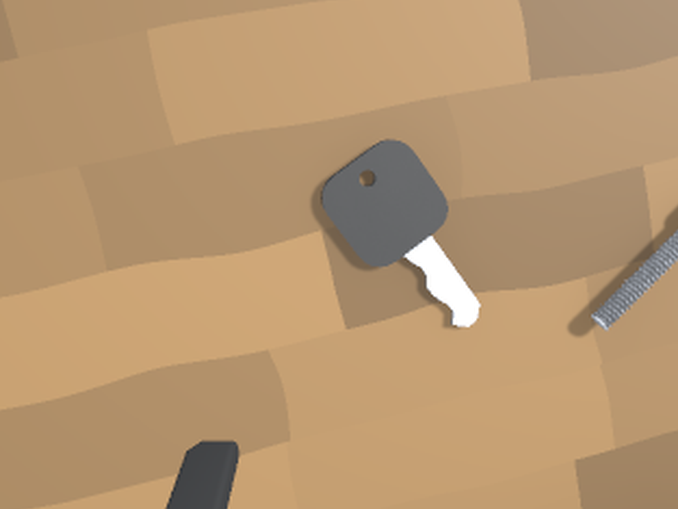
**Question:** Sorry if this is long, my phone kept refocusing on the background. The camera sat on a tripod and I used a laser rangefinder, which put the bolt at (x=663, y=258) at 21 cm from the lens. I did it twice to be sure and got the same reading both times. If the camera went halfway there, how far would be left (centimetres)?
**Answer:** 10.5 cm.

